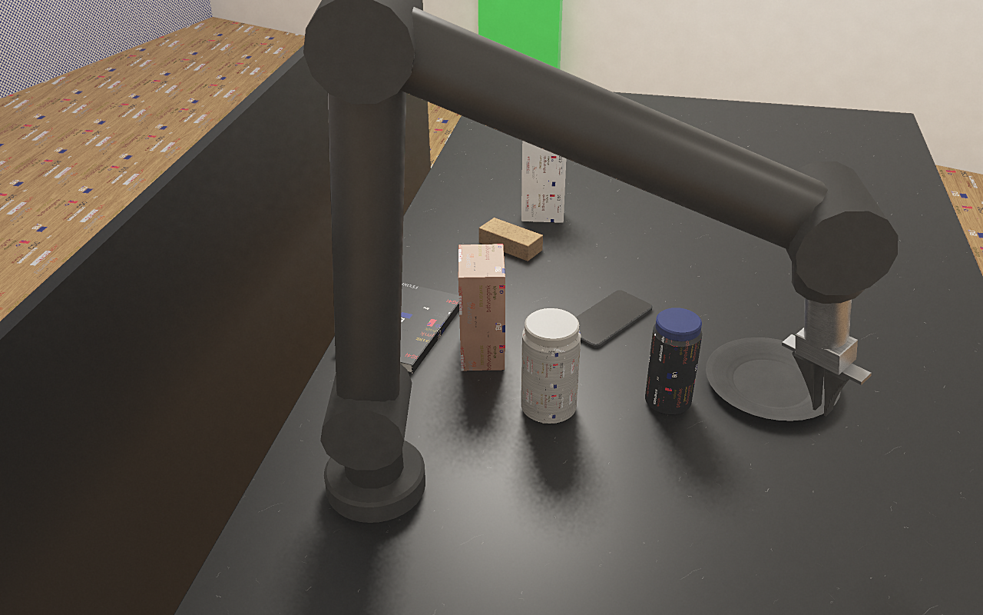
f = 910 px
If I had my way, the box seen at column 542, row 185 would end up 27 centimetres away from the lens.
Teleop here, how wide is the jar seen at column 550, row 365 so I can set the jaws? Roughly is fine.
8 centimetres
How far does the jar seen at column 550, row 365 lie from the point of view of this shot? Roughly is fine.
121 centimetres
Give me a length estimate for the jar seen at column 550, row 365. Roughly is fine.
16 centimetres
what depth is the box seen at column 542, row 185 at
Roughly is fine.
169 centimetres
